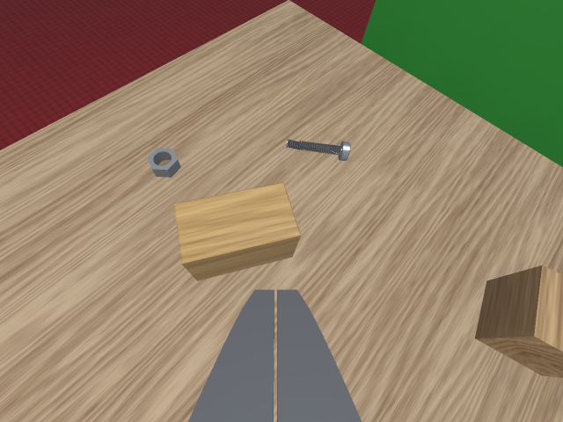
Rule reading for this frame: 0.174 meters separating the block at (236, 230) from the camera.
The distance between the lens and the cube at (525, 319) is 0.172 meters.
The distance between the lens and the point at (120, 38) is 1.761 meters.
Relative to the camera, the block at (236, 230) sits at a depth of 0.174 meters.
